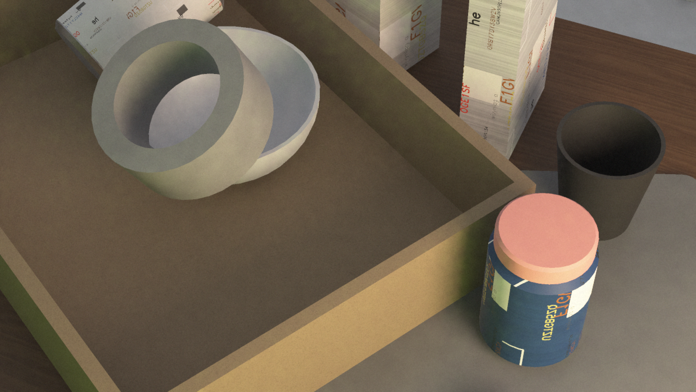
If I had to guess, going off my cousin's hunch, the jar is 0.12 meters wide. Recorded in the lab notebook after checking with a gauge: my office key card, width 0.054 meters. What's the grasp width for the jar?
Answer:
Approx. 0.064 meters.
